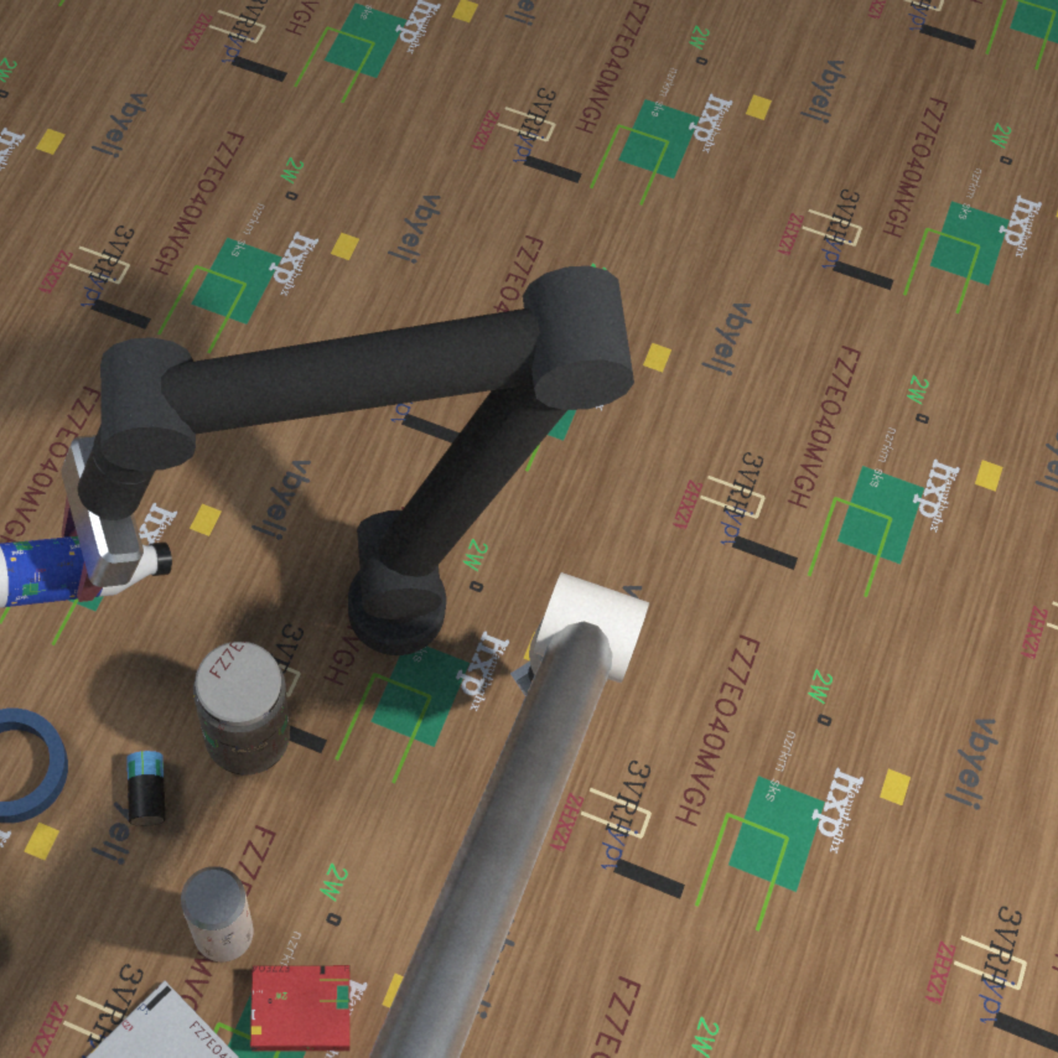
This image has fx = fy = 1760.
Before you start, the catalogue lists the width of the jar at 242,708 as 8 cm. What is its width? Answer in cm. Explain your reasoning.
Actual size = 8.0 cm (given)
So the width is 8.0 cm.
